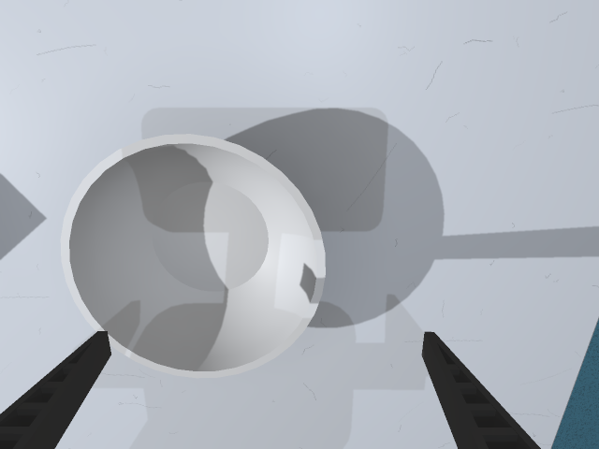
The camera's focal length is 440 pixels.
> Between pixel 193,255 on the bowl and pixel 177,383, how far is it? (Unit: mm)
68 millimetres.
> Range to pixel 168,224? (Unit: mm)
181 millimetres.
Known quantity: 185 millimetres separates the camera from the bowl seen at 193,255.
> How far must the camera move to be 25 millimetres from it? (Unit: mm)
160 millimetres.
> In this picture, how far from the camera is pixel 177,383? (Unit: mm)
210 millimetres.
